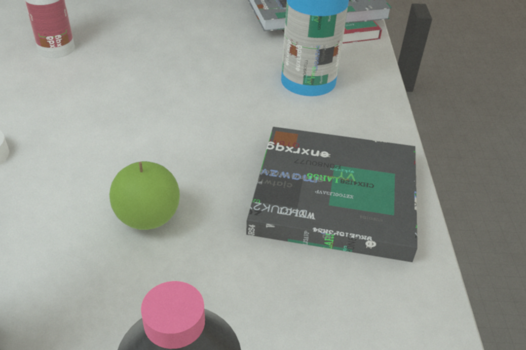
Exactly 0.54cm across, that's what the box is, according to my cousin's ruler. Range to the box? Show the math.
0.54cm can't be right, so I'll go by the picture.
Real span ≈ 14.6 cm
Opposite edges: (258, 178), (416, 204)
Apparent span = √((416 - 258)² + (204 - 178)²) = 160 px
Focal length ≈ 570 px
Distance from the camera = focal length × real span / apparent span = 570 × 14.6 / 160 = 52.0 cm
